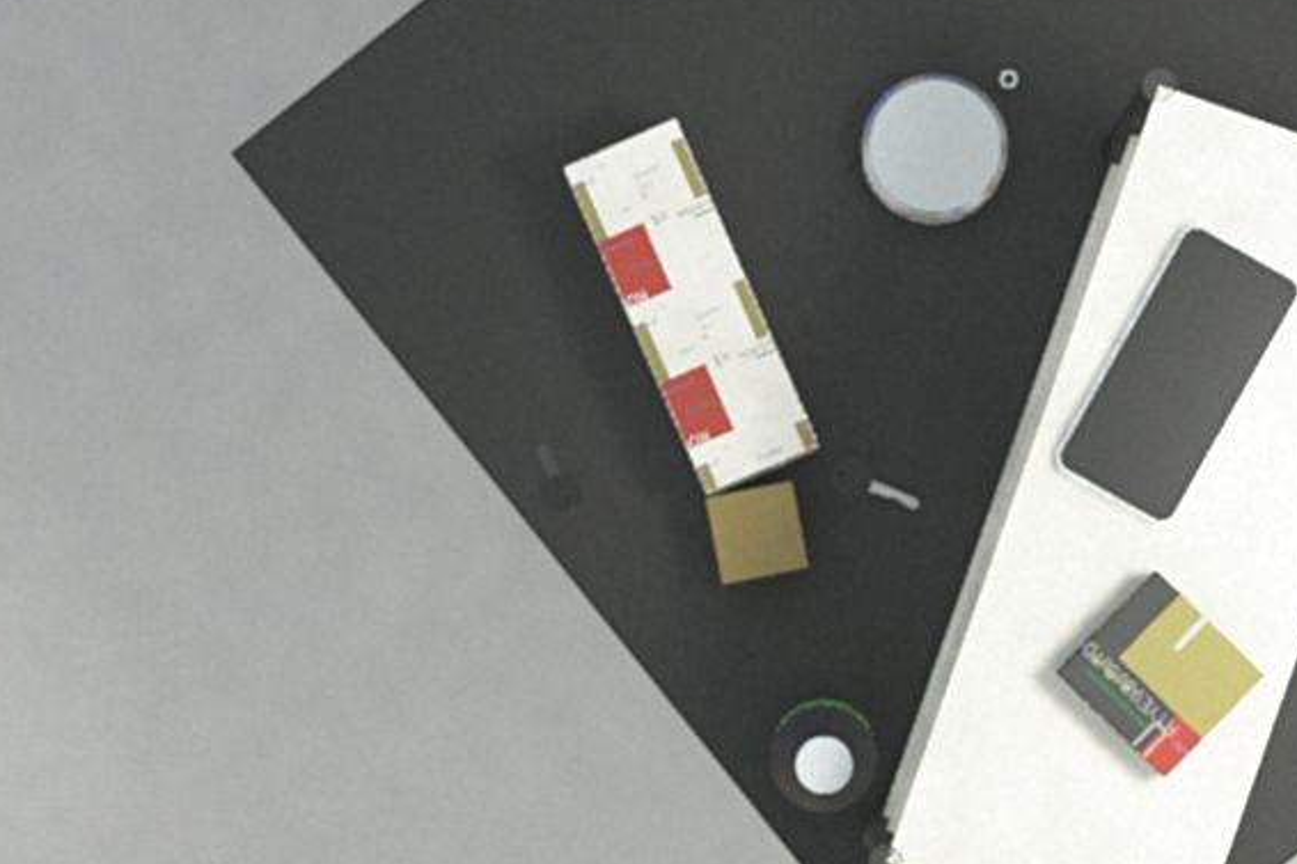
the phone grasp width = 7 centimeters
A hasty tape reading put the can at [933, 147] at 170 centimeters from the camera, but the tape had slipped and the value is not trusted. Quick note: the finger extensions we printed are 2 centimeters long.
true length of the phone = 15 centimeters
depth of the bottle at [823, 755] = 218 centimeters
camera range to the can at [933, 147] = 238 centimeters
